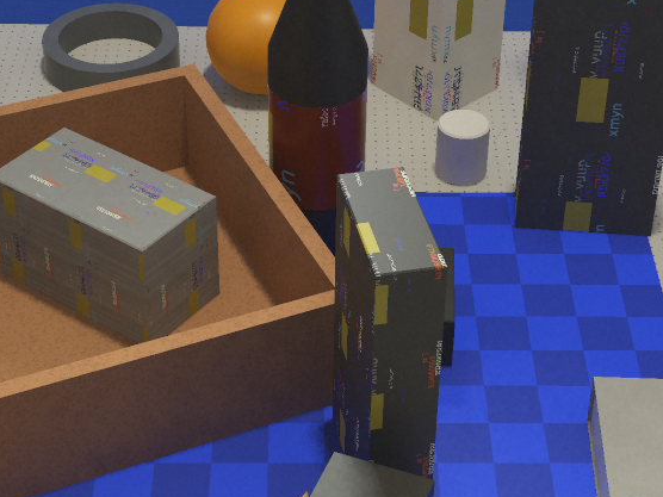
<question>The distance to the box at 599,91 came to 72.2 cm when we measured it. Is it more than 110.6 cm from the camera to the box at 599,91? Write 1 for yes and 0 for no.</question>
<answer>0</answer>
